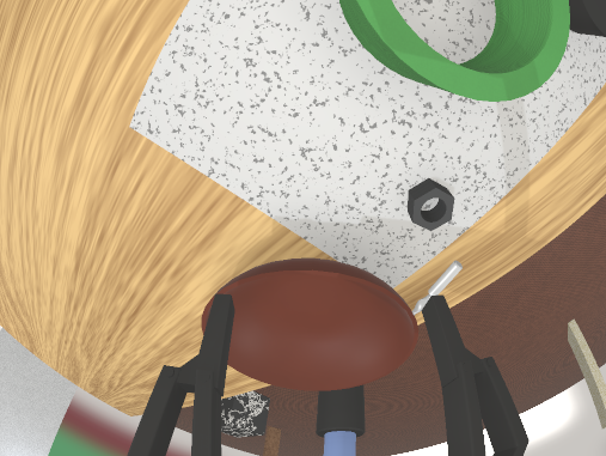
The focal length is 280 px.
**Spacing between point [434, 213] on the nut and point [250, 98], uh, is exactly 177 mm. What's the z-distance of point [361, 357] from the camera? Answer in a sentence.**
It's 312 mm away.

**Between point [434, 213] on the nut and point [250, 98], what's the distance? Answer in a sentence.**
The stated value is 177 mm.

